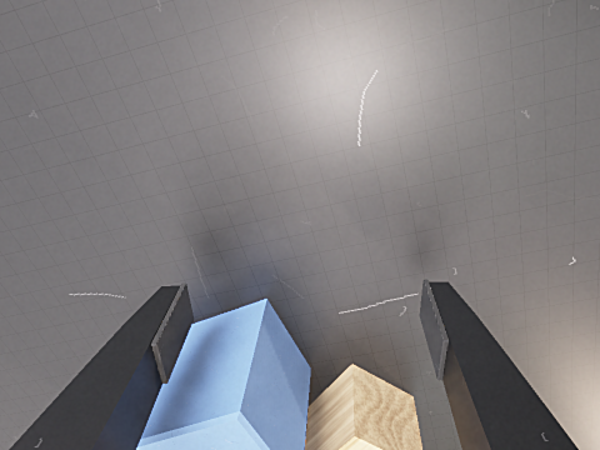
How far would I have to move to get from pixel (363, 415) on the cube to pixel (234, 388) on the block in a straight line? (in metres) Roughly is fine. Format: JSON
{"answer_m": 0.06}
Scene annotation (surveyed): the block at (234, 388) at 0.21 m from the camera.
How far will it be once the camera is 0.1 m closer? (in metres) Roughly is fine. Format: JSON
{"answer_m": 0.11}
